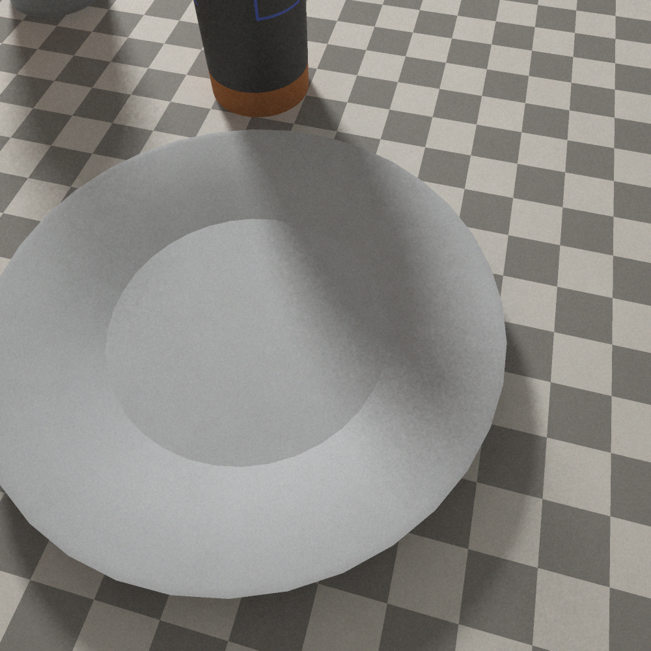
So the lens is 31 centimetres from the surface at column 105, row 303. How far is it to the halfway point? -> 15.5 centimetres.
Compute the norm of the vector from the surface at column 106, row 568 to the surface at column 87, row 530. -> 2 centimetres.
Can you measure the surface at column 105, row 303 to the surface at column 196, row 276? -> 5.2 centimetres.
